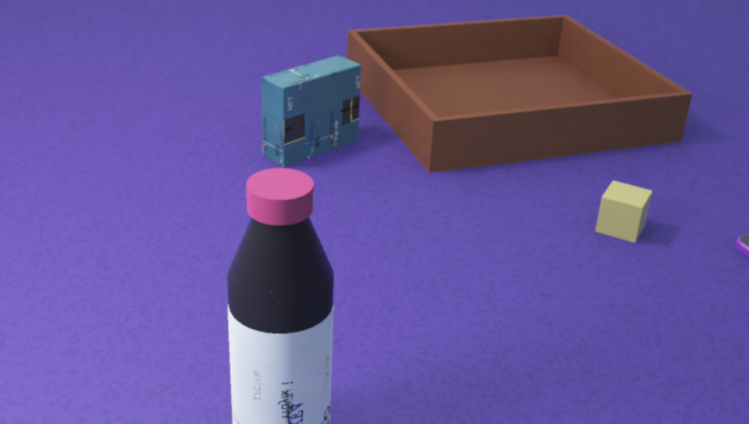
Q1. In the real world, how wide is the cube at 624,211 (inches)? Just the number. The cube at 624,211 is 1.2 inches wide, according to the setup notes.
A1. 1.2

